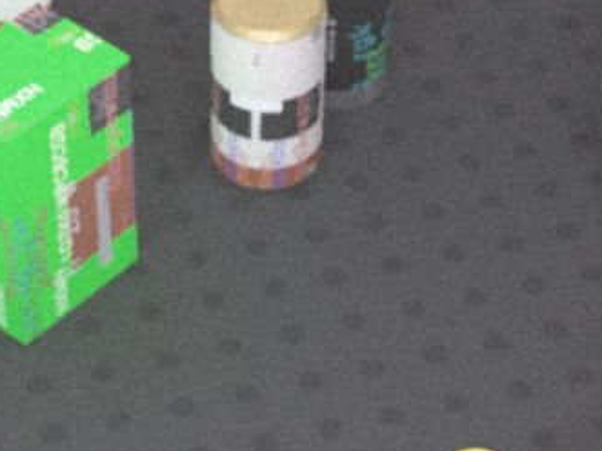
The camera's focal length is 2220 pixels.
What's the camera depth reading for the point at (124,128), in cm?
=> About 120.9 cm.
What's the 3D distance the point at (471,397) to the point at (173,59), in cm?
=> About 33 cm.
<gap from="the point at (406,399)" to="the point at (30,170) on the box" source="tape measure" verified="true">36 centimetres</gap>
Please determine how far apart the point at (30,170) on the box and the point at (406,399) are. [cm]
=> 36 cm.
